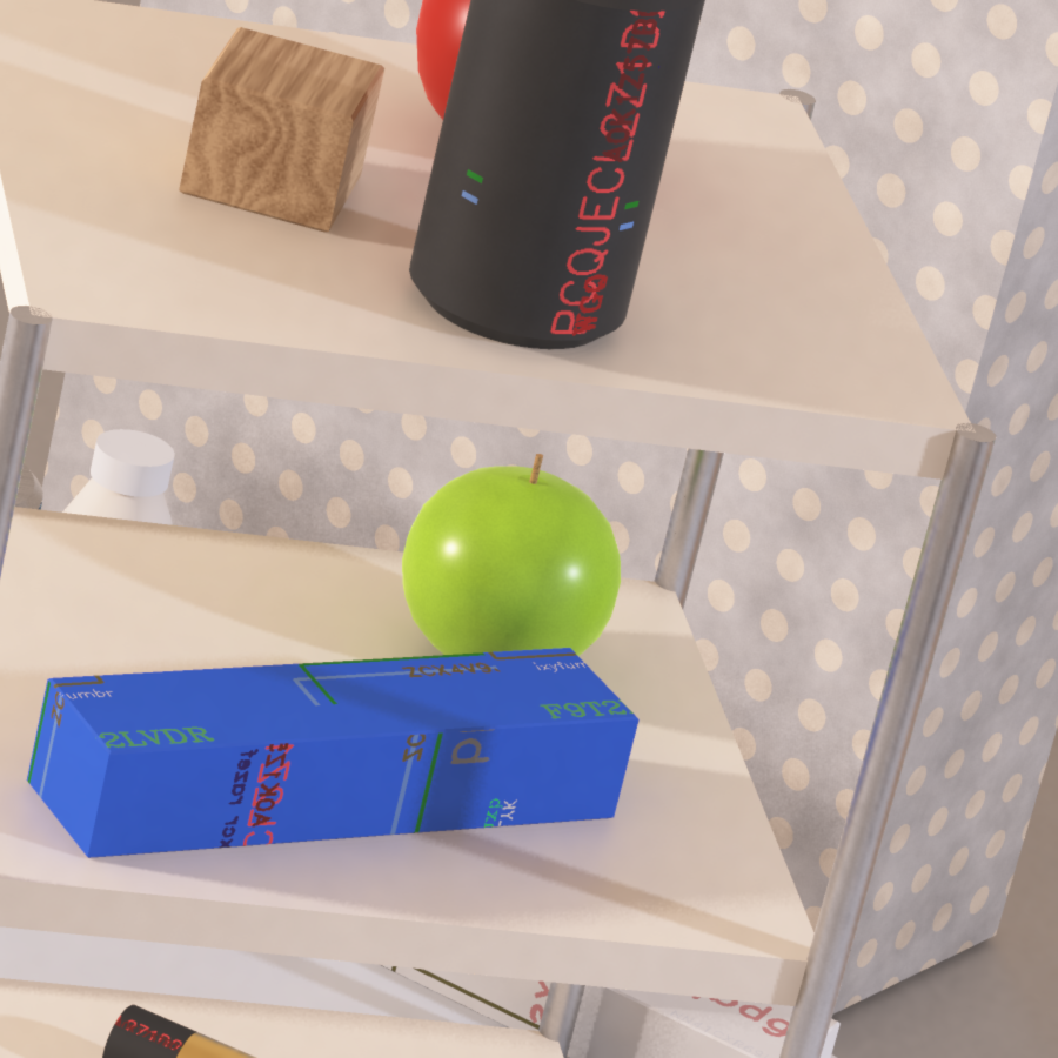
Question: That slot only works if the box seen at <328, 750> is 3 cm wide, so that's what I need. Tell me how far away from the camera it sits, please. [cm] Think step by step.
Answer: Actual size: about 5.8 cm
Edge pixels: (328, 663), (338, 839)
Apparent size = sqrt((338 - 328)^2 + (839 - 663)^2) = 176 px
Focal length: about 5760 px
Distance = focal length * actual size / apparent size = 5760 * 5.8 / 176 = 189.8 cm
